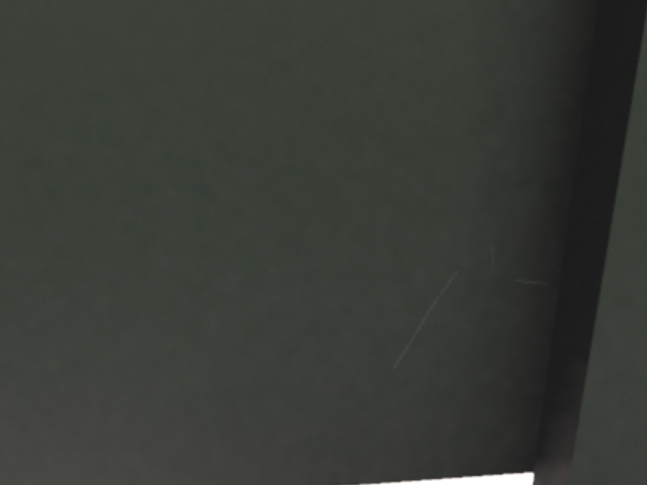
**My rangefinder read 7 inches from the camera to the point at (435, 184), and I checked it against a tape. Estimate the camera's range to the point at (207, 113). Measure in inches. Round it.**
7 inches

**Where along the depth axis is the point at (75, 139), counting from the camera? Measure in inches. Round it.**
7 inches

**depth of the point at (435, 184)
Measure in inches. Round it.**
7 inches

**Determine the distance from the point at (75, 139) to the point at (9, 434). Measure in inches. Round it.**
3 inches

